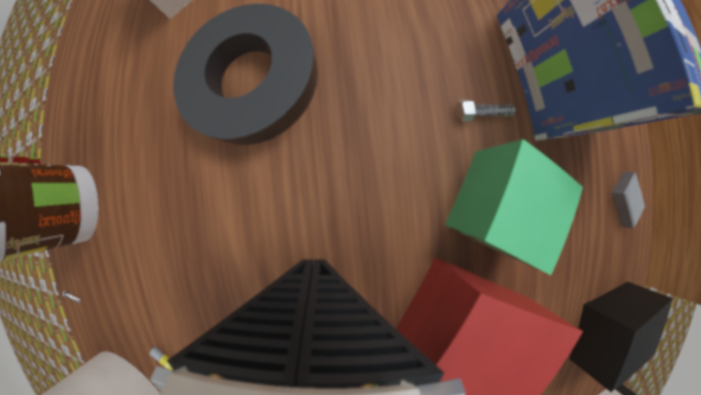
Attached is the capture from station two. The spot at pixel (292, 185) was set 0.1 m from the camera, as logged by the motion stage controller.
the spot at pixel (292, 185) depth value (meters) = 0.1
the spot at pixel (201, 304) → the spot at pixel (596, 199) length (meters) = 0.209
